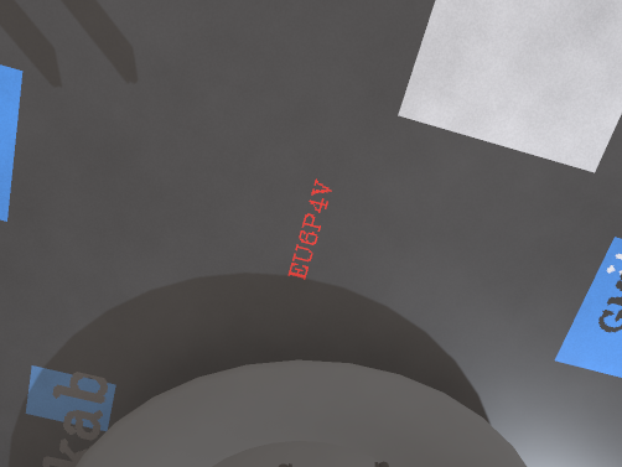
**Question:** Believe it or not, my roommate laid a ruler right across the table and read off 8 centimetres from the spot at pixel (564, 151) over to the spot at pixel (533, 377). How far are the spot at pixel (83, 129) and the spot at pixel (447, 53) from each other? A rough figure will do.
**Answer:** It comes to 11 centimetres.

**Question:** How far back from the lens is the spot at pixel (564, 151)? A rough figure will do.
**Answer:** It's 16 centimetres away.

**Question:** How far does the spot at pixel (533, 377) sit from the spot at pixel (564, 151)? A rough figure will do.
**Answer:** It comes to 8 centimetres.

